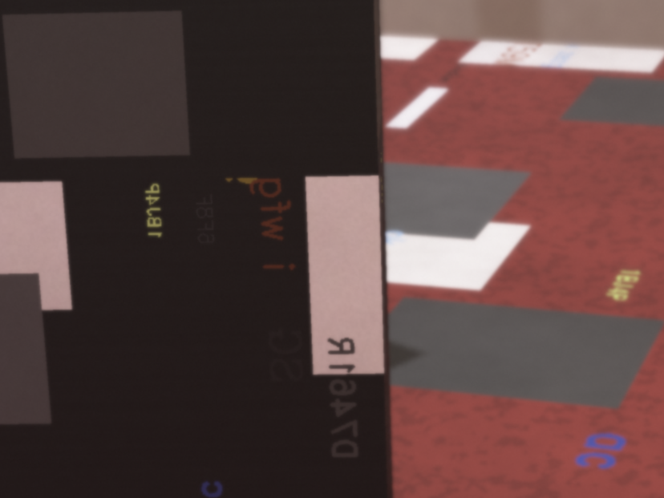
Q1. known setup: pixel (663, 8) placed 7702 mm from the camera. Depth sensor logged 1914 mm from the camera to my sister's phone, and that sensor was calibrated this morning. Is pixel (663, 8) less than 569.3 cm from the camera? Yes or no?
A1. No.

